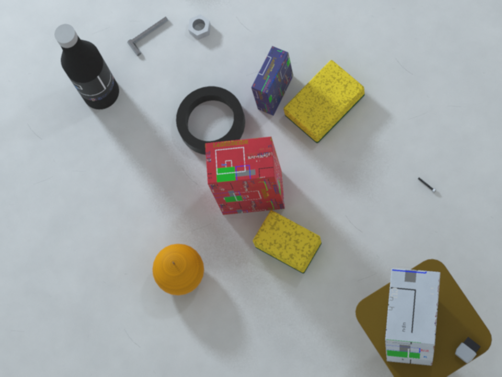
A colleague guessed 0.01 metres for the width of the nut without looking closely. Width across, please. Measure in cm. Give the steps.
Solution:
Depth: about 205.2 cm
Edge pixels: (188, 31), (210, 22)
Apparent span = sqrt((210 - 188)^2 + (31 - 22)^2) = 24 px
Focal length: about 1280 px
Real span = depth * apparent span / focal length = 205.2 * 24 / 1280 = 3.8 cm
